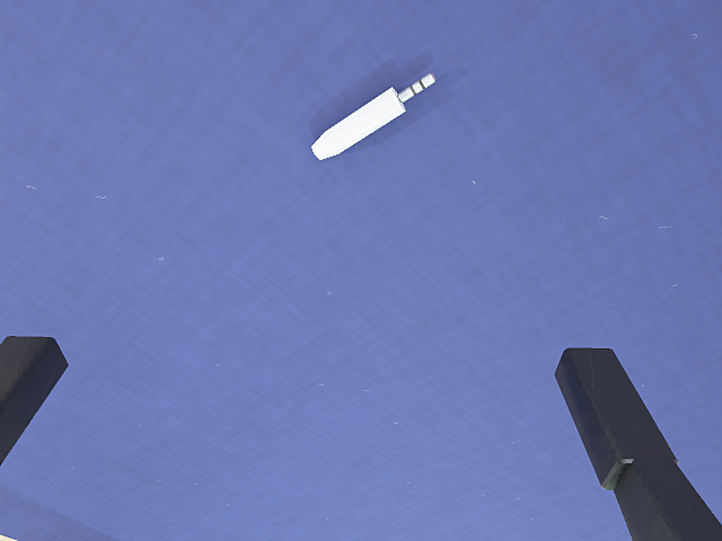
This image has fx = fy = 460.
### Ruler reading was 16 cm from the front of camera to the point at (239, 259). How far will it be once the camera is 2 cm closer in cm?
14

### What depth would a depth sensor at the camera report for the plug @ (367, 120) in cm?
12.2

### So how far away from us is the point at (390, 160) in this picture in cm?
13.6

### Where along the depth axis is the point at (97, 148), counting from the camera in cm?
13.6

